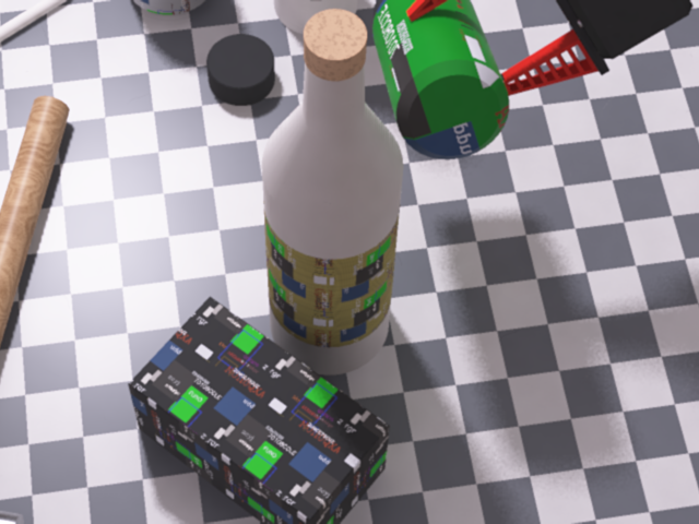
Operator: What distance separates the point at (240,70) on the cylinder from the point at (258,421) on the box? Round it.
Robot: about 28 centimeters
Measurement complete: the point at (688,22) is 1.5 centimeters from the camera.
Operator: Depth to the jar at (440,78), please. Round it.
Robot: about 86 centimeters
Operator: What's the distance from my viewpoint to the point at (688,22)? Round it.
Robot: That 1.5 centimeters doesn't fit this picture. I'd estimate 114 centimeters.
